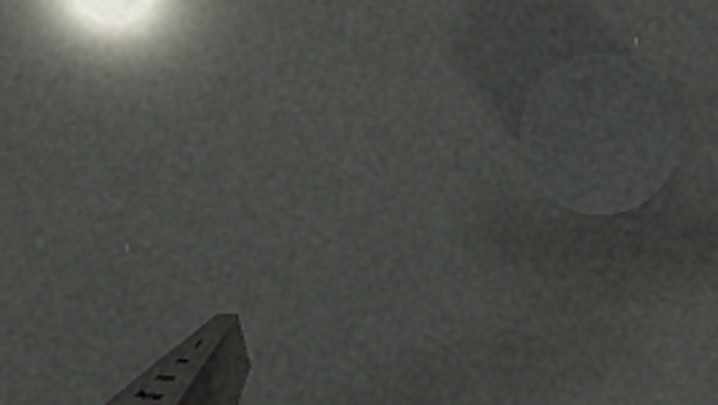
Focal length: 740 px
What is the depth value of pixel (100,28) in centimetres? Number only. 28
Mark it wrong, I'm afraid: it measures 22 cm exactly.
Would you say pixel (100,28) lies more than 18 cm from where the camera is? Yes
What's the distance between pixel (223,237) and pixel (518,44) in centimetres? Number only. 10
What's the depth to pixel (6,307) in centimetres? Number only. 25
